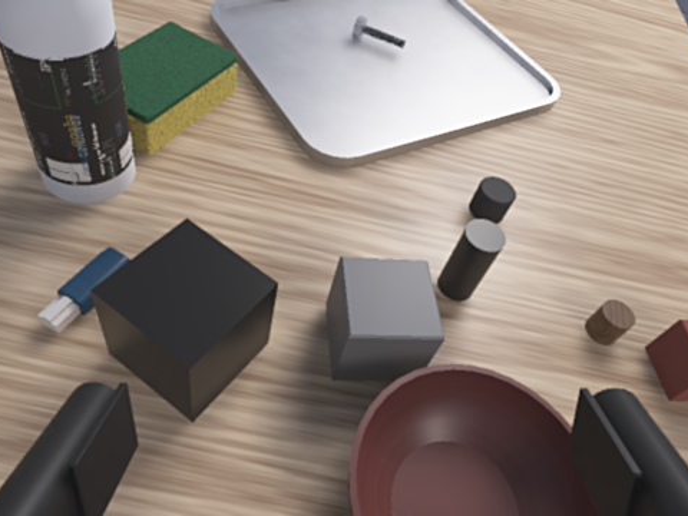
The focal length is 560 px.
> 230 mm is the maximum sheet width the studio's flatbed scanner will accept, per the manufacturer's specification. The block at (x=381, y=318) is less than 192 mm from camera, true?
no
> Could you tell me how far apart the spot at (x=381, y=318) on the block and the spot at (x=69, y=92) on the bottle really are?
189 mm
